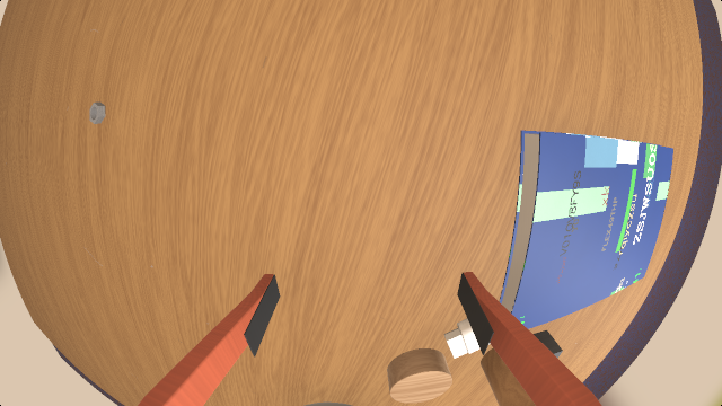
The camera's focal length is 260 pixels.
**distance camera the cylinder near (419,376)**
13.7 cm

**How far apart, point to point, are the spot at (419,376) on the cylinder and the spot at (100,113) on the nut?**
27 cm

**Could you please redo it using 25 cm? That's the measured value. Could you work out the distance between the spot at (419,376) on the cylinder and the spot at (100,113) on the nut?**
25 cm

